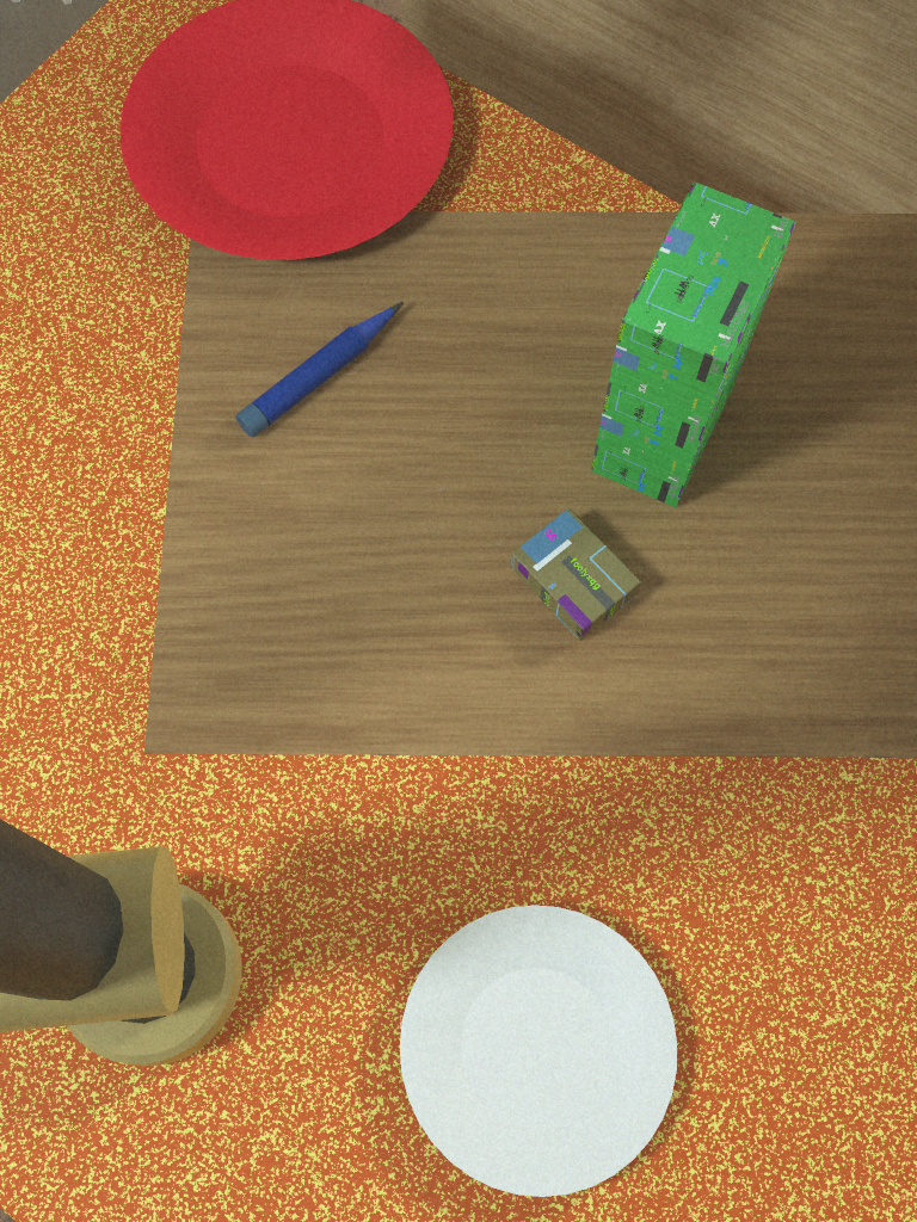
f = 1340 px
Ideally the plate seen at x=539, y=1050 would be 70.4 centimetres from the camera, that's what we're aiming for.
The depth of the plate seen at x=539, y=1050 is 73.4 centimetres.
